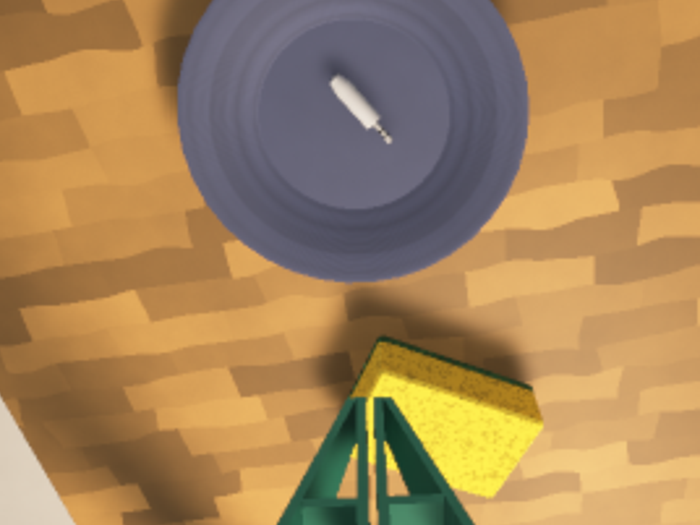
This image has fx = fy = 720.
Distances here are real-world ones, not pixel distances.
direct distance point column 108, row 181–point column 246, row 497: 25.8 cm
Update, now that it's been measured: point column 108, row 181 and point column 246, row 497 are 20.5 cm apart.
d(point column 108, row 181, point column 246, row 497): 20.5 cm
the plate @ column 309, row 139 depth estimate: 31.4 cm
